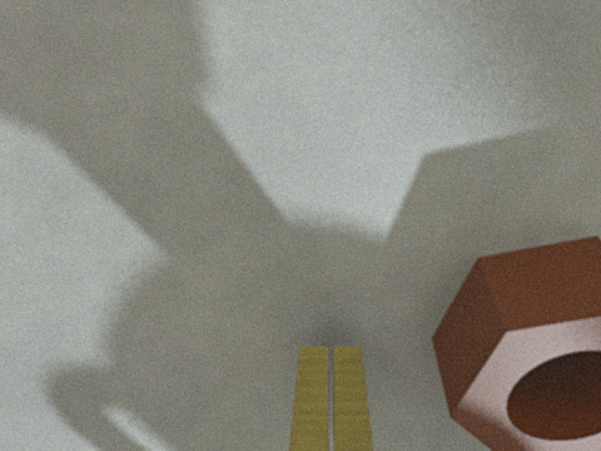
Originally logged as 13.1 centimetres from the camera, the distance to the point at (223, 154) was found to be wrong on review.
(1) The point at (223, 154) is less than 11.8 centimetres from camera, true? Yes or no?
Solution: Yes
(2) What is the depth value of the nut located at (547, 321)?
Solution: About 9 centimetres
